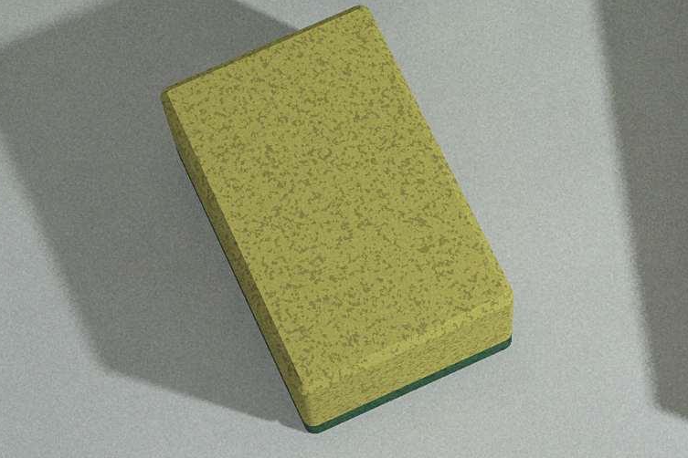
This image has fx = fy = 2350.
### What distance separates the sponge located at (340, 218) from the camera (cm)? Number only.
55

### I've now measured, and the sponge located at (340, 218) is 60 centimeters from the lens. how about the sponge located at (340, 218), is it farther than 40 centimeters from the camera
Yes

